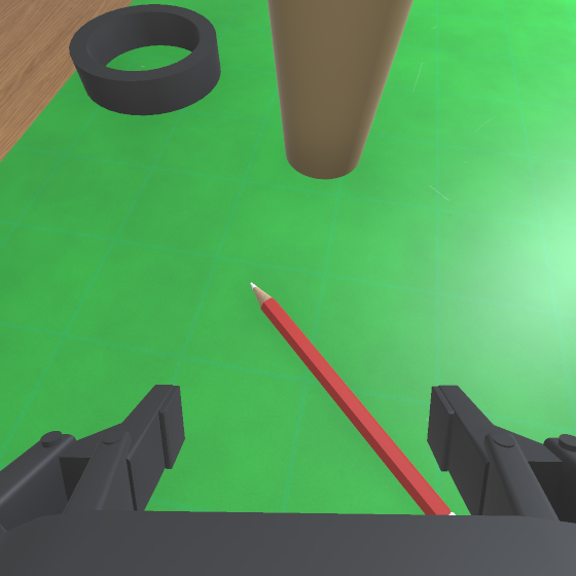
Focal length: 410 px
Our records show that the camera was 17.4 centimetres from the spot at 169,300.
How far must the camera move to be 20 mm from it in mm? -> That would be 154 mm.
